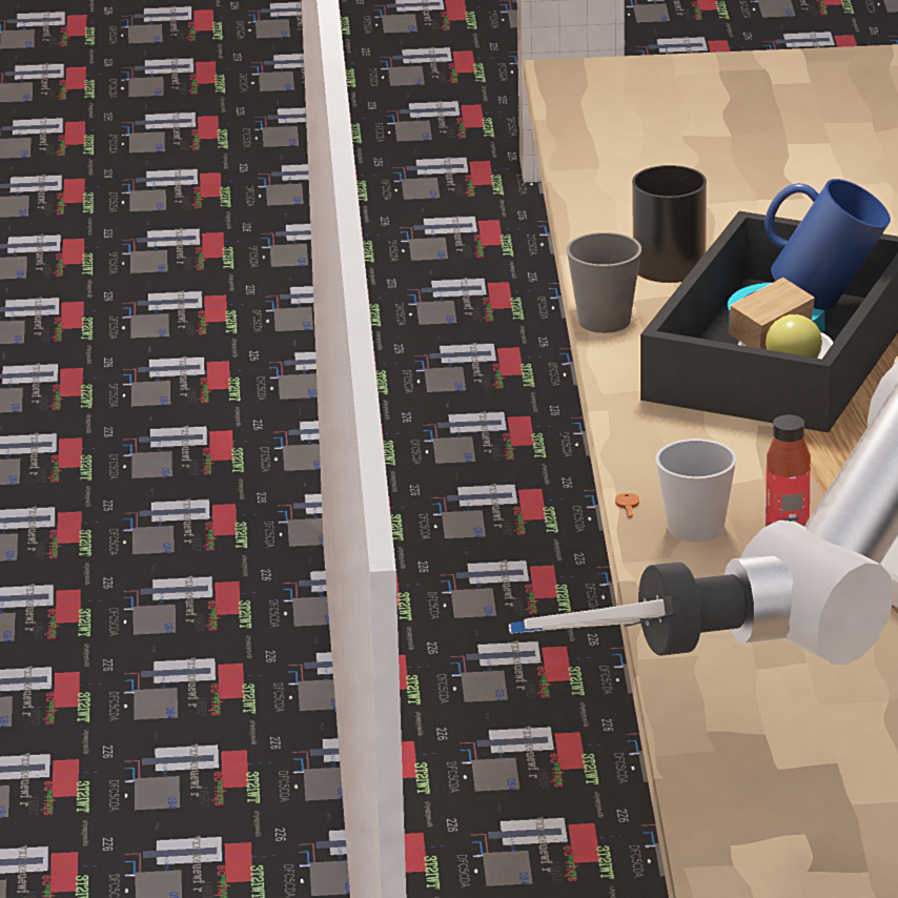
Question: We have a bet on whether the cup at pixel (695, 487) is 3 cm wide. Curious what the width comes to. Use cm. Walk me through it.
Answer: Depth ≈ 464.5 cm
Edges: (661, 490), (730, 490)
Size in the image = 730 - 661 = 69 px
Focal length ≈ 4870 px
True size = depth * size in the image / focal length = 464.5 * 69 / 4870 = 6.6 cm
